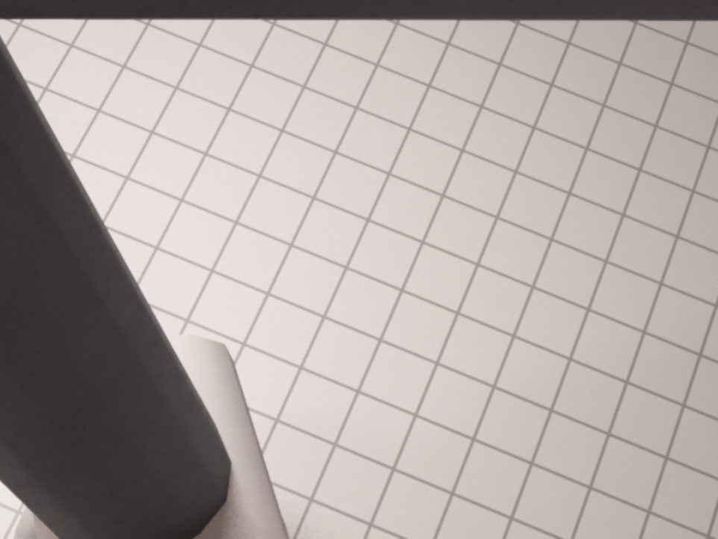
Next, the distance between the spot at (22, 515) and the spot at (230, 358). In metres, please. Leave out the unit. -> 0.149
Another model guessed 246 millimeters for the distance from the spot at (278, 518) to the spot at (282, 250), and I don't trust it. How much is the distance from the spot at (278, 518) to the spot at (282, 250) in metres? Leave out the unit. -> 0.254
